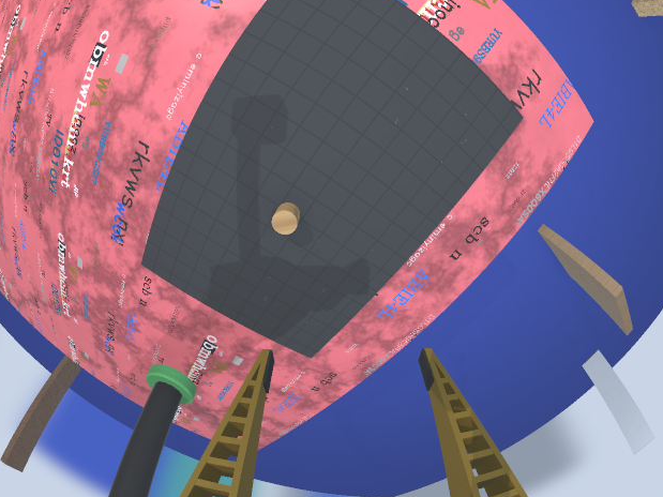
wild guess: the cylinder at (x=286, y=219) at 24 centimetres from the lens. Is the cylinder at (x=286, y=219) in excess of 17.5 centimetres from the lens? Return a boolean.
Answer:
true
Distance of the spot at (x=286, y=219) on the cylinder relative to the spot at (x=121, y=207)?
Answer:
19.4 centimetres
